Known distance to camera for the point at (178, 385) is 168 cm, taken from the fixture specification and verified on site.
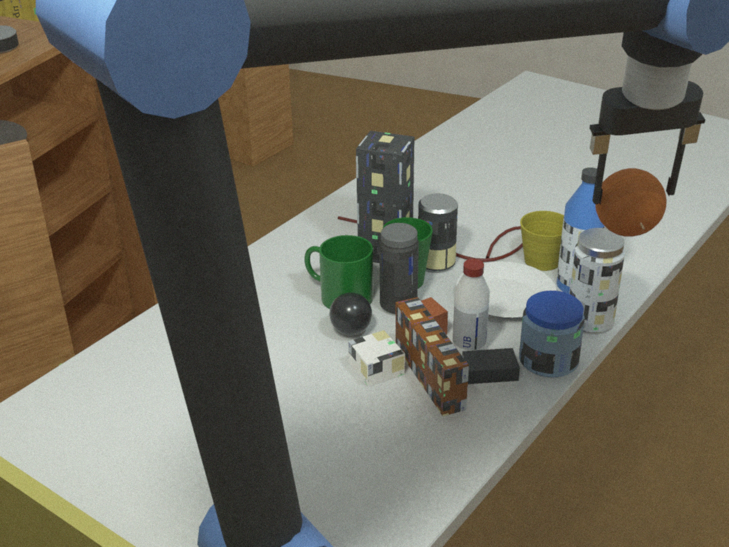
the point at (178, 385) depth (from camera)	168 cm.
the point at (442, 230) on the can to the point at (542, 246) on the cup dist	20 cm.
